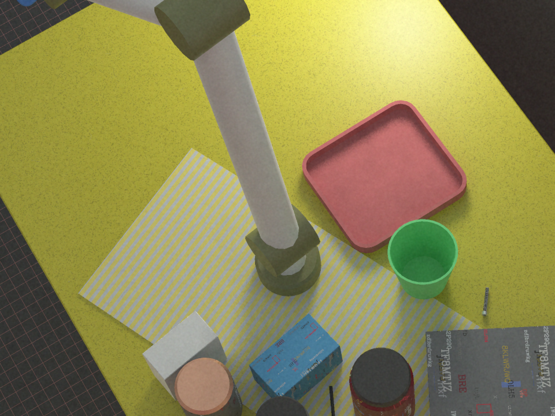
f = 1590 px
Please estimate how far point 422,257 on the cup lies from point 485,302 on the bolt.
The distance is about 0.1 metres.
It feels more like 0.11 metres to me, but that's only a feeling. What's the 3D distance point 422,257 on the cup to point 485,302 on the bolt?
Around 0.1 metres, point to point.
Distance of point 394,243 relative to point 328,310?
~0.14 metres
